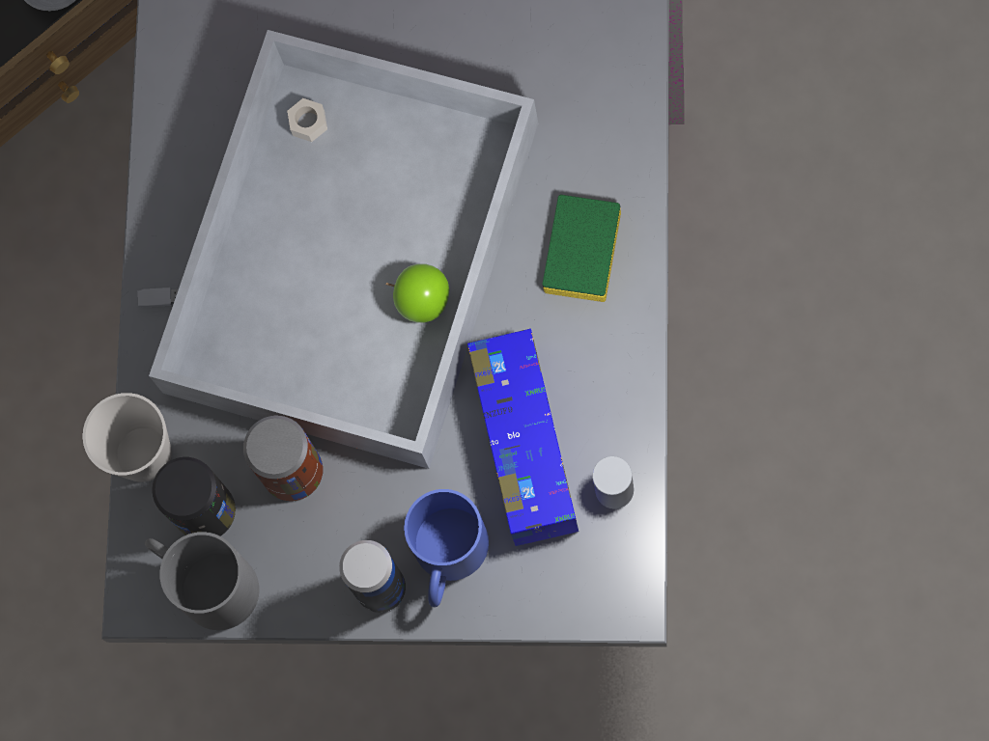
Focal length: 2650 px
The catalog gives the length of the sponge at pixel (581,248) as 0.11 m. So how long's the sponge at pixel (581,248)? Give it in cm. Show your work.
Actual span ≈ 11.0 cm (as stated)
Answer: 11.0 cm
